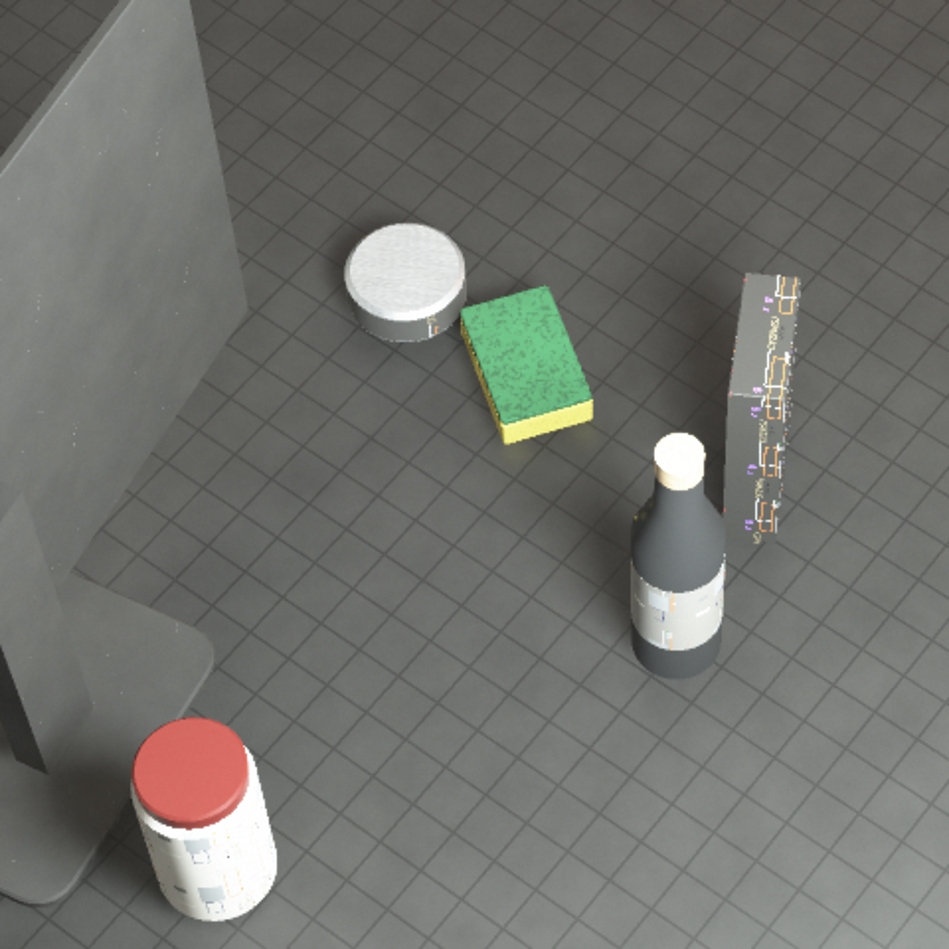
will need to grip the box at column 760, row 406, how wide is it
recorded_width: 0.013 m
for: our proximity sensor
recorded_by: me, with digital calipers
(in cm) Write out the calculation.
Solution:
Depth ≈ 194.6 cm
Endpoints: (729, 406), (790, 411)
Apparent size = sqrt((790 - 729)^2 + (411 - 406)^2) = 61 px
Focal length ≈ 3070 px
Physical size = depth * apparent size / focal length = 194.6 * 61 / 3070 = 3.9 cm
